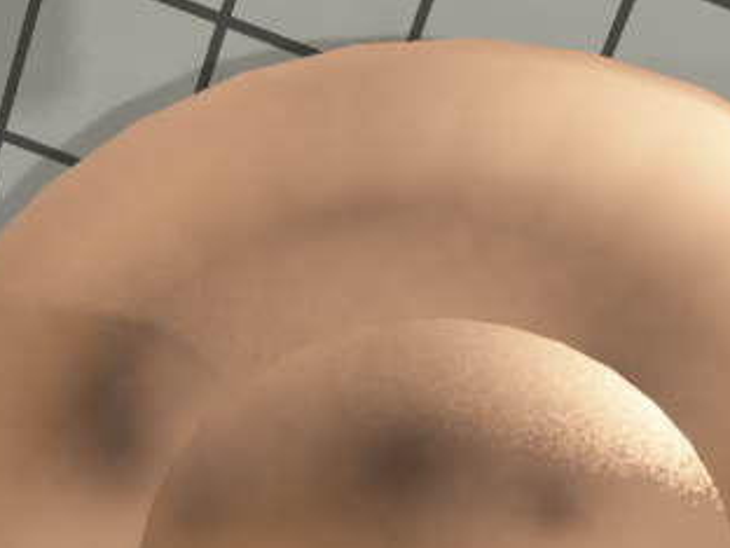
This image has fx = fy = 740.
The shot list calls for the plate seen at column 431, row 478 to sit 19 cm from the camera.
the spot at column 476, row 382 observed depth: 15.6 cm
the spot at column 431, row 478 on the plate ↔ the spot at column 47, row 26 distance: 12.5 cm
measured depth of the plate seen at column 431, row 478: 15.7 cm
